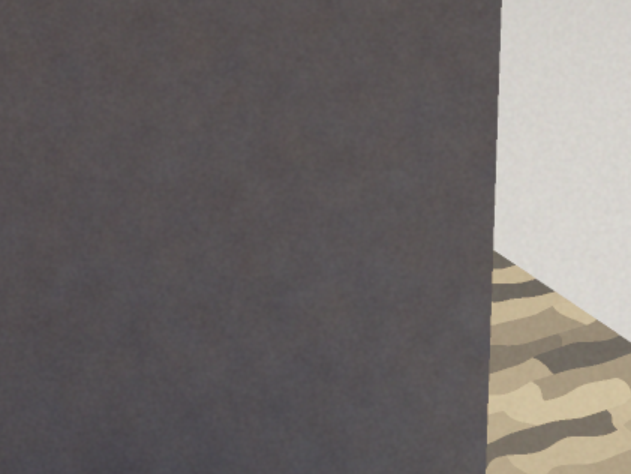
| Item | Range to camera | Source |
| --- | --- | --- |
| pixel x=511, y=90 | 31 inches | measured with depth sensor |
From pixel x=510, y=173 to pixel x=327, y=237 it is 12 inches.
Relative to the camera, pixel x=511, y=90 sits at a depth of 31 inches.
